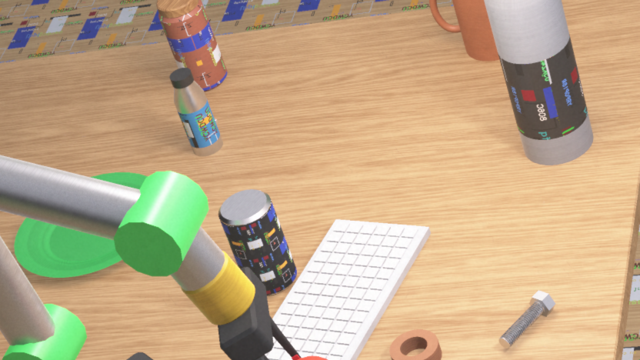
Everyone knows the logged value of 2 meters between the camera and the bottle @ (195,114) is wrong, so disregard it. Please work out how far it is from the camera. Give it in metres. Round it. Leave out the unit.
2.7

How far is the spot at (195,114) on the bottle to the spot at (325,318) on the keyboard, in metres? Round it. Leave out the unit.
0.4

